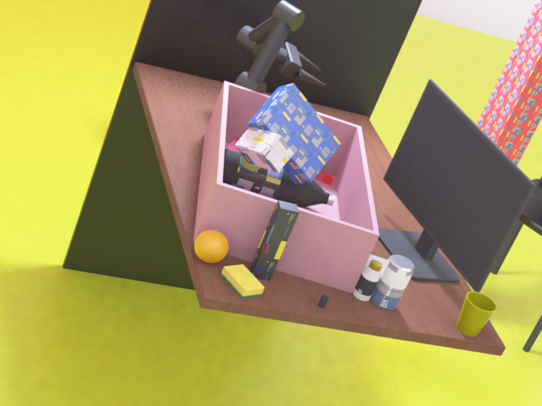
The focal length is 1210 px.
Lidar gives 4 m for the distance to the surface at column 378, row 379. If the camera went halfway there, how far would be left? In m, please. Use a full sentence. It works out to 2 m.
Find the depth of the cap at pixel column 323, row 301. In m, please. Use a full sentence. The distance from the camera to the cap at pixel column 323, row 301 is 2.74 m.
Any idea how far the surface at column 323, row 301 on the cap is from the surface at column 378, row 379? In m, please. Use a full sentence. The distance from the surface at column 323, row 301 on the cap to the surface at column 378, row 379 is 1.34 m.
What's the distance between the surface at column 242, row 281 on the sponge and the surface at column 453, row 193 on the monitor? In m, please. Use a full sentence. Between the surface at column 242, row 281 on the sponge and the surface at column 453, row 193 on the monitor, the distance is 0.65 m.
